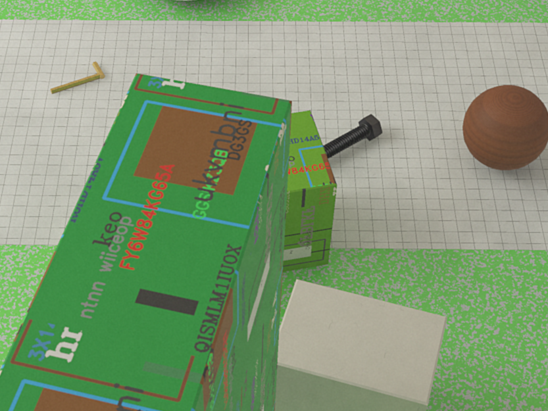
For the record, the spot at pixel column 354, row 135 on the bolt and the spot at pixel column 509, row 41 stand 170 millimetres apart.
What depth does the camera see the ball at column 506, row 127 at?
approx. 695 millimetres
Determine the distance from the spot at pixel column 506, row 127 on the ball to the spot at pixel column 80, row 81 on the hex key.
approx. 311 millimetres
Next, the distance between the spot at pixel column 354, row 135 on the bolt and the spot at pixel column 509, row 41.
170 millimetres
